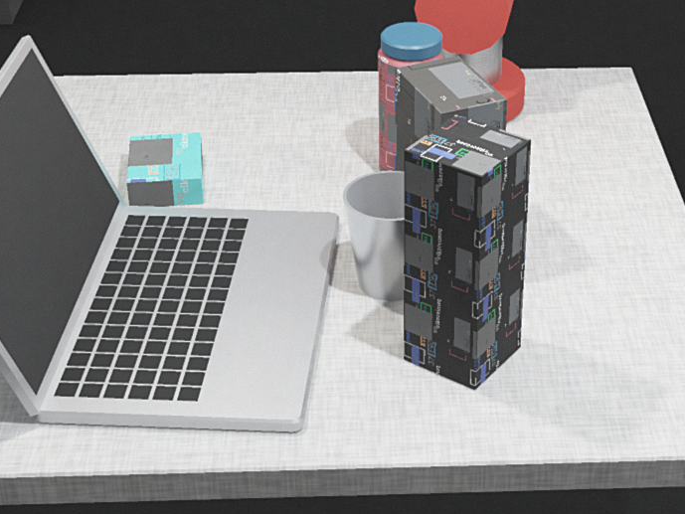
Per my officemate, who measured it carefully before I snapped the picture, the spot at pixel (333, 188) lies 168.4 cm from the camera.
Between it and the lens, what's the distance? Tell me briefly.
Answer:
According to the information above, 168.4 cm.
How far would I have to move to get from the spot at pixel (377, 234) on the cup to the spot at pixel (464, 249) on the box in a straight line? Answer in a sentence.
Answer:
I get 16.2 cm.
